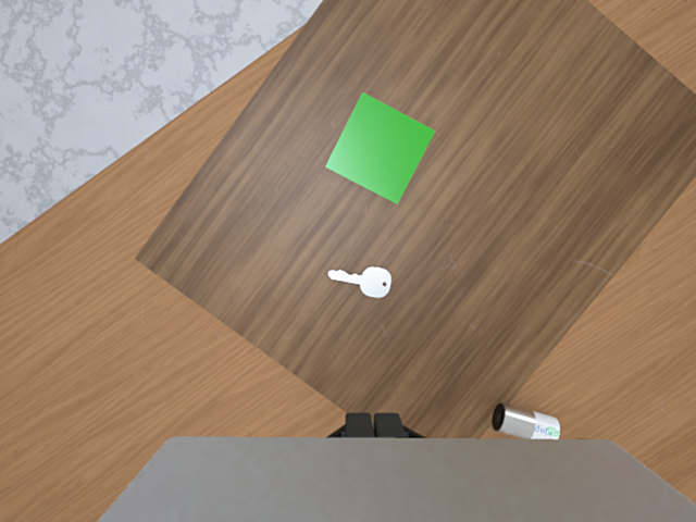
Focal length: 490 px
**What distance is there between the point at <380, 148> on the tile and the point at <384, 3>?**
Somewhere around 116 millimetres.

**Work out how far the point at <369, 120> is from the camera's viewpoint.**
Estimated at 404 millimetres.

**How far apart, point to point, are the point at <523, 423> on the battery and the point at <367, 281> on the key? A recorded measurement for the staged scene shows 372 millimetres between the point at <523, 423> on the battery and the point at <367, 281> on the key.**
372 millimetres, going by the figure you gave.

